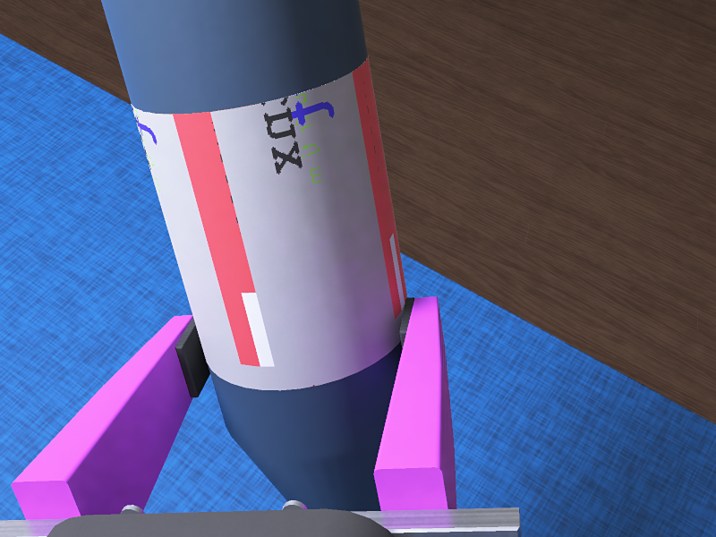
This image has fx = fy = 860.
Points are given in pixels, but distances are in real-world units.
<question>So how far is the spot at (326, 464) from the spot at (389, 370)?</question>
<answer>3.1cm</answer>
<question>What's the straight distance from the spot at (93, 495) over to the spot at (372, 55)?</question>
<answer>171.6cm</answer>
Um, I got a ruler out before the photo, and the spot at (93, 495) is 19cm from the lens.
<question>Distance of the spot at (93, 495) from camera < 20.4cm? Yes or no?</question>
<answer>yes</answer>
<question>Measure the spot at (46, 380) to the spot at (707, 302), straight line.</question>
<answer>125.9cm</answer>
